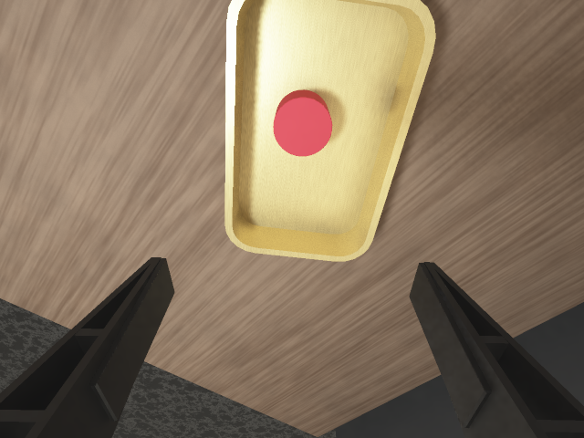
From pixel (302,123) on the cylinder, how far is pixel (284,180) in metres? approx 0.08 metres
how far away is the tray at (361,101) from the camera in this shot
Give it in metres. About 0.29 metres.
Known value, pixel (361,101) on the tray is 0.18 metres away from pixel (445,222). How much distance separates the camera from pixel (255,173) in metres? 0.34 metres from the camera.
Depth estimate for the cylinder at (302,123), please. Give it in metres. The camera is 0.28 metres from the cylinder at (302,123).
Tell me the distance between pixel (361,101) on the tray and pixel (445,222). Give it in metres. It's 0.18 metres.
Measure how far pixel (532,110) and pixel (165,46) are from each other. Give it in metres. I get 0.35 metres.
